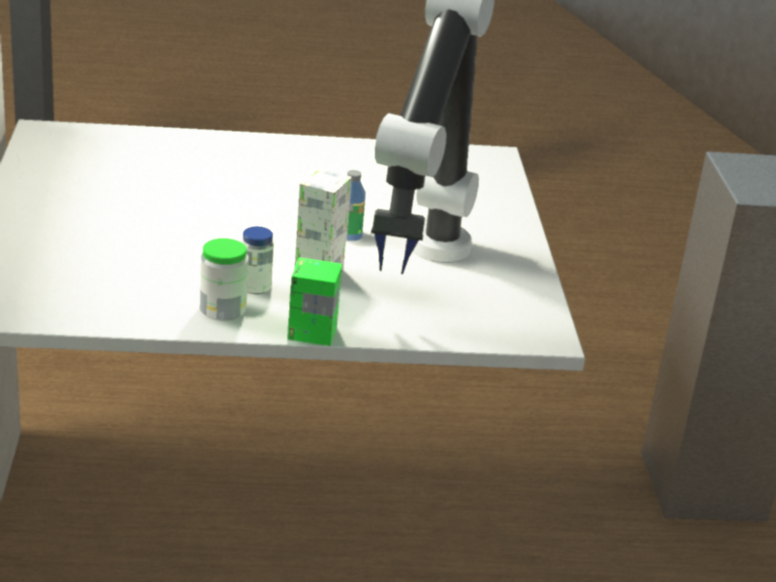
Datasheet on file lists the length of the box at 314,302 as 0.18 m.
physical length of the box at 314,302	0.18 m
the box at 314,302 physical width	0.11 m
